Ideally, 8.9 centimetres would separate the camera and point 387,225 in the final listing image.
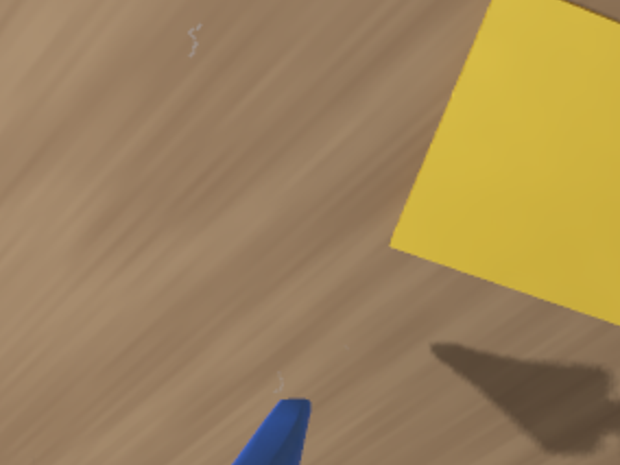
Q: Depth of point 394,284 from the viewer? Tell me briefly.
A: I'd estimate 17.1 centimetres.
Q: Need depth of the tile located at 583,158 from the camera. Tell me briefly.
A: The tile located at 583,158 sits about 13.7 centimetres away.
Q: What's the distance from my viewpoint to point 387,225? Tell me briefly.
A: 16.2 centimetres.
